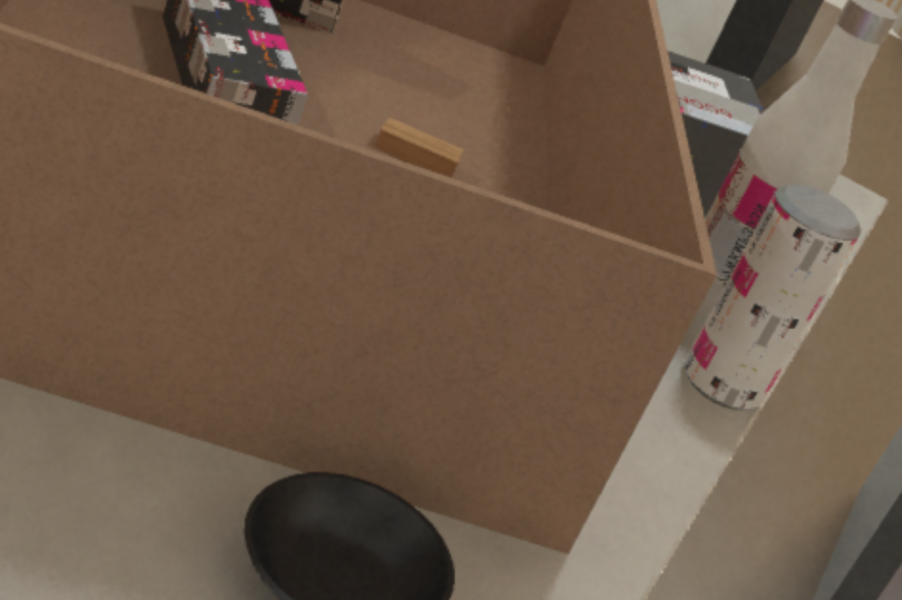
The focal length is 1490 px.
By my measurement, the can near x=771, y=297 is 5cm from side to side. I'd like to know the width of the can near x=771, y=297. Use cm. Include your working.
Actual size = 5.0 cm (given)
So the width is 5.0 cm.
